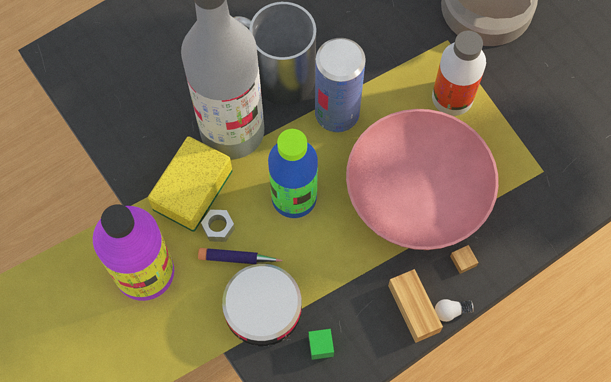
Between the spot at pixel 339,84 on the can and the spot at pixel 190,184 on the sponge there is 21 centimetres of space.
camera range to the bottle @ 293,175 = 104.4 centimetres
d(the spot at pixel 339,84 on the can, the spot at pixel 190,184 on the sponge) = 21 centimetres
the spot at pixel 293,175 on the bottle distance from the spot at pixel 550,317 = 97.1 centimetres
